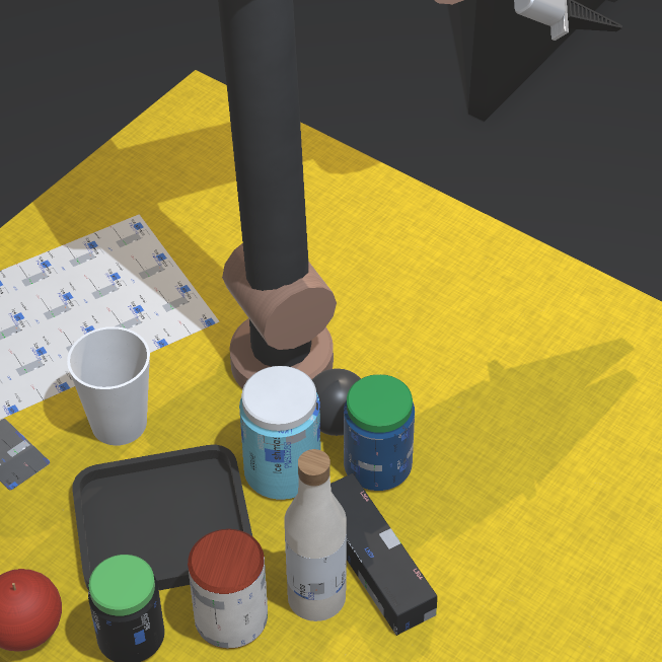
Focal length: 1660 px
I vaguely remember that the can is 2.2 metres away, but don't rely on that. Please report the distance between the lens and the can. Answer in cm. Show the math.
Physical size ≈ 7.2 cm
Opposite edges: (190, 591), (265, 585)
Size in the image = √((265 − 190)² + (591 − 585)²) = 75 px
Depth = focal length × physical size ÷ size in the image = 1660 × 7.2 ÷ 75 = 159.4 cm
